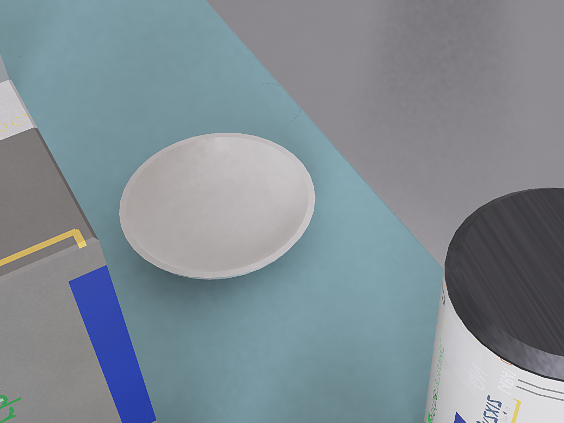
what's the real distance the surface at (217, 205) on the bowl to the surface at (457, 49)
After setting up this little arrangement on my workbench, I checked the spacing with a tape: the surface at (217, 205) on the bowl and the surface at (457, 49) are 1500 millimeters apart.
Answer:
1500 millimeters, going by the figure you gave.
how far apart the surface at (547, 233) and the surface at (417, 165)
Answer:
1393 millimeters
